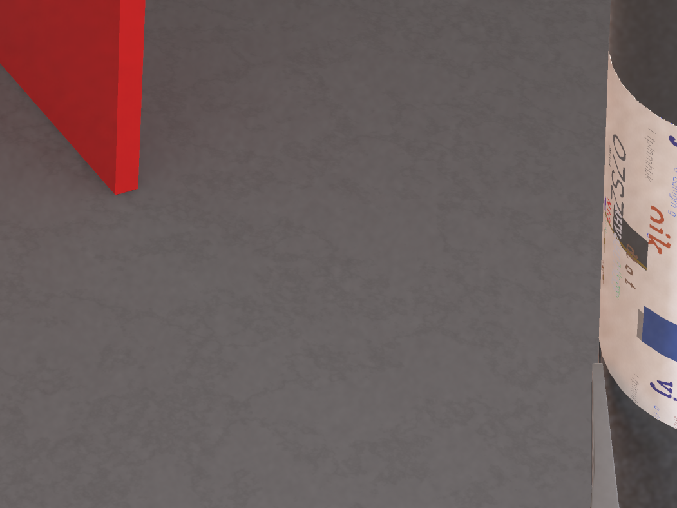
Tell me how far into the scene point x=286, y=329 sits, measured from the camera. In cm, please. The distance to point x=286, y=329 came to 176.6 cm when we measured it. 176.6 cm
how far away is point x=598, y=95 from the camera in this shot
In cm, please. 237.3 cm
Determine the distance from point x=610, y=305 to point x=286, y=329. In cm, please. 137.6 cm
